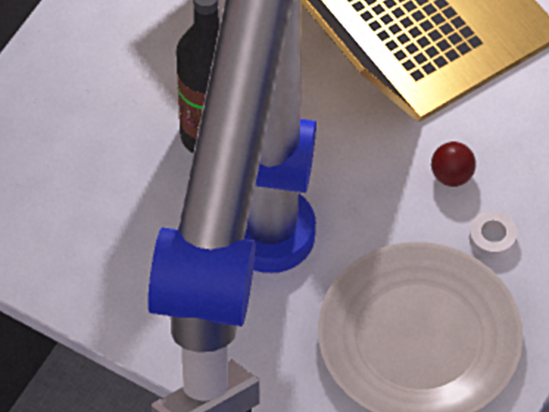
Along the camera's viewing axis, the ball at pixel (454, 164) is 2.82m out.
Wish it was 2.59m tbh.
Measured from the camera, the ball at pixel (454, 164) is 2.82m away.
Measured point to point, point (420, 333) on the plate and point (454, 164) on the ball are 0.22m apart.
